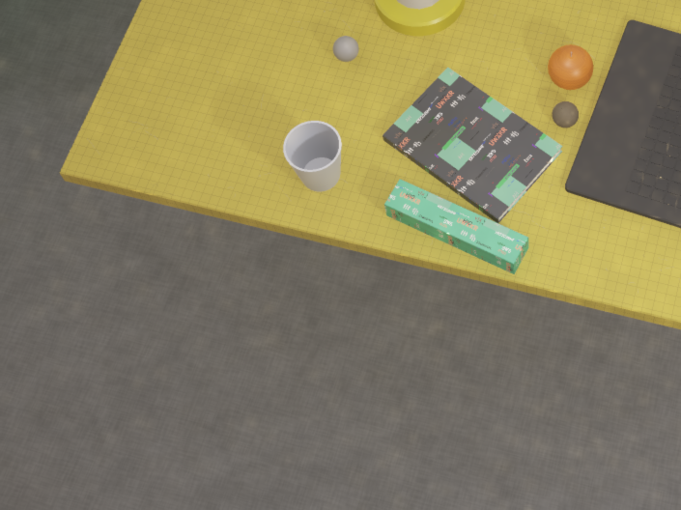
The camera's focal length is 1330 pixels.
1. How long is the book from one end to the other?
0.22m
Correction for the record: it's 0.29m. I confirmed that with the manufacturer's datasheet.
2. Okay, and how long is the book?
0.29m
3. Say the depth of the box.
2.44m
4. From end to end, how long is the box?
0.28m
